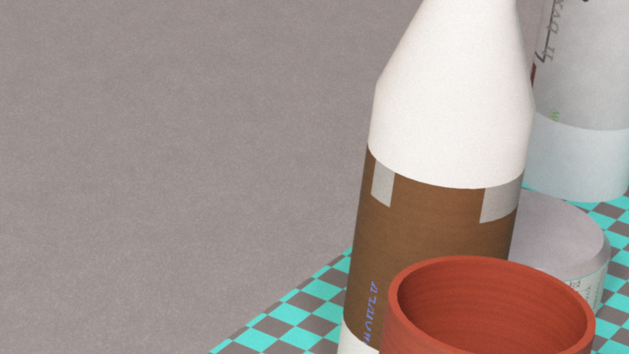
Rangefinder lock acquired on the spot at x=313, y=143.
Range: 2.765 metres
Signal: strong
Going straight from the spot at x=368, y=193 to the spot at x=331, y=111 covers 2.246 metres.
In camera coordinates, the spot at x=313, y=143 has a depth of 2.765 metres.
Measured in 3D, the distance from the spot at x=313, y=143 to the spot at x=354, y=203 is 0.184 metres.
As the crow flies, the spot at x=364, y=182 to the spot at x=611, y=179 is 0.238 metres.
